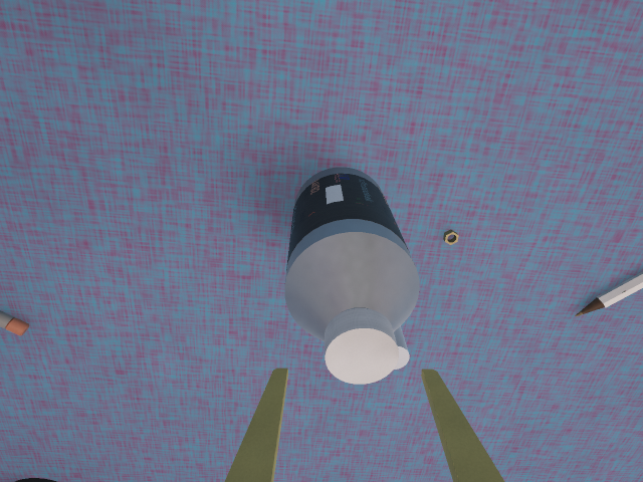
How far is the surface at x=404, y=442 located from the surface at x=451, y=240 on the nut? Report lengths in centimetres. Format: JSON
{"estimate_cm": 23.7}

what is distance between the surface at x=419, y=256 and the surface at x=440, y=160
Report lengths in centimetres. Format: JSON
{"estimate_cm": 7.8}

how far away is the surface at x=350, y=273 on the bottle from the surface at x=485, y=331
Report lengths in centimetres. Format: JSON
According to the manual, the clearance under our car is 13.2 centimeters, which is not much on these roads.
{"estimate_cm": 22.8}

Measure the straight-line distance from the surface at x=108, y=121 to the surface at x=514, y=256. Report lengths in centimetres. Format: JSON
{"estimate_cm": 31.3}

